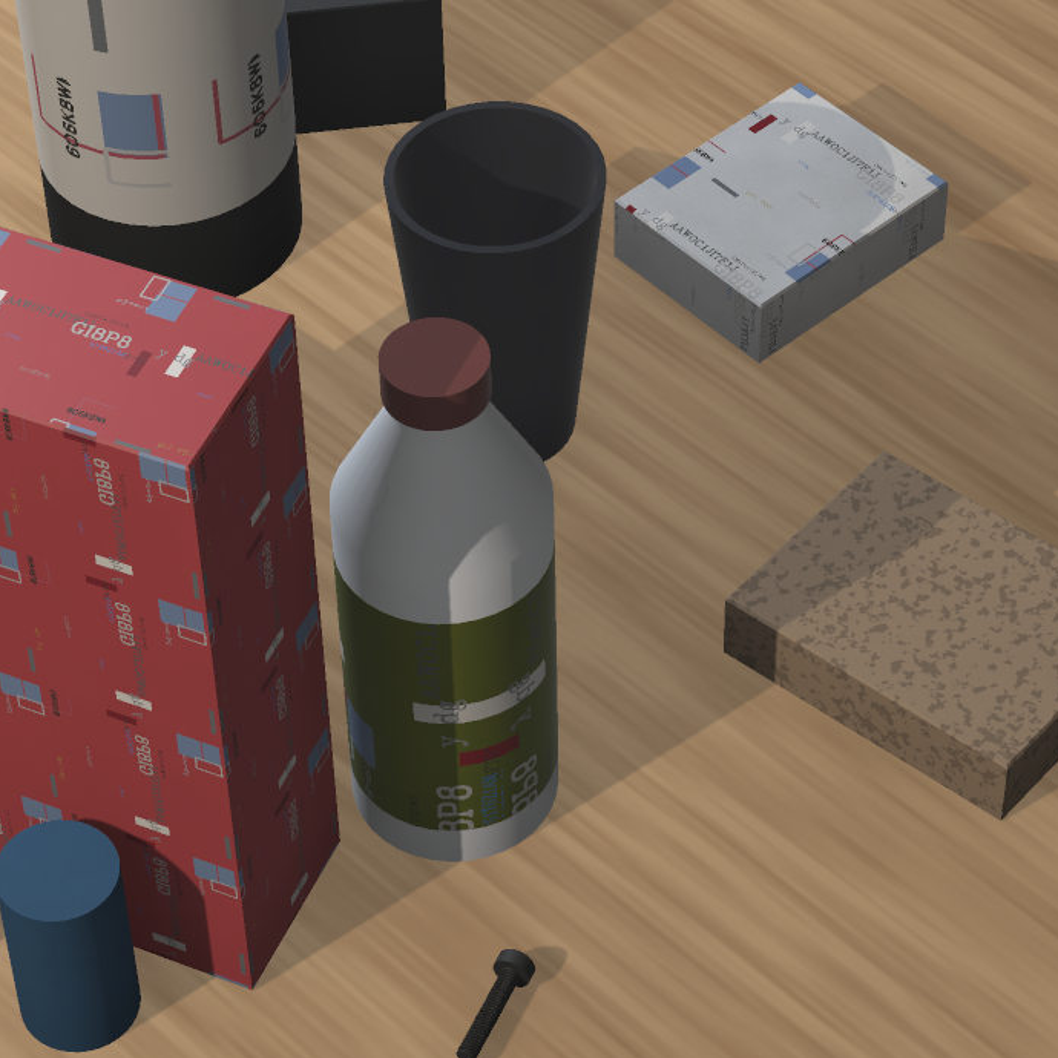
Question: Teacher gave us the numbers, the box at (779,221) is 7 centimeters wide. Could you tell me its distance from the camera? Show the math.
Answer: True size = 7.0 cm (given)
Edges: (668, 294), (891, 145)
Size in pixels = √((891 - 668)² + (294 - 145)²) = 268 px
Focal length ≈ 3810 px
Depth = focal length · true size / size in pixels = 3810 · 7.0 / 268 = 99.5 cm
